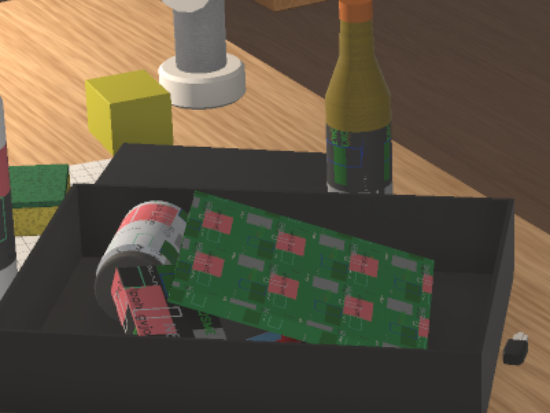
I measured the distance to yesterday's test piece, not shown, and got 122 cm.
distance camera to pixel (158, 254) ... 210 cm.
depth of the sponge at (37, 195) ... 231 cm.
